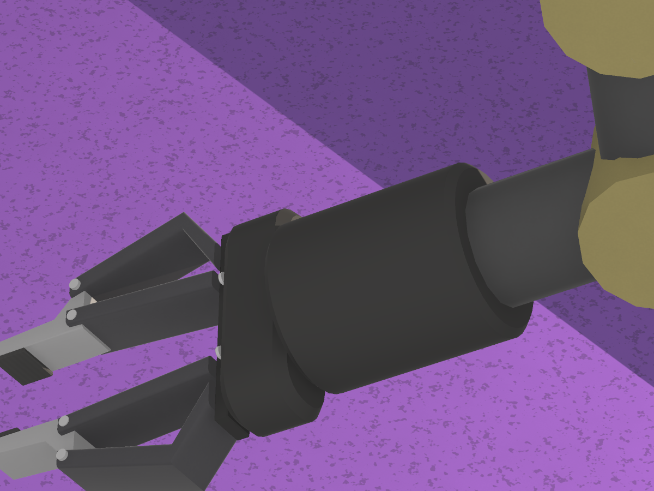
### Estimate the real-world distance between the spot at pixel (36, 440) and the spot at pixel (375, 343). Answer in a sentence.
That's roughly 5.9 inches.

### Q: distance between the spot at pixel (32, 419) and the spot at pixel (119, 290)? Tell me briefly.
Approximately 19.6 inches.

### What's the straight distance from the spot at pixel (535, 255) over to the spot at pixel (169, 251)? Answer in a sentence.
It's about 6.9 inches.

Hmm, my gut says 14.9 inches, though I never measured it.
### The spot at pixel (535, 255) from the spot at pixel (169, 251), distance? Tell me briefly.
Approximately 6.9 inches.

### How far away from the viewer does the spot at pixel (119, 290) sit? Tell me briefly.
45.3 inches, roughly.

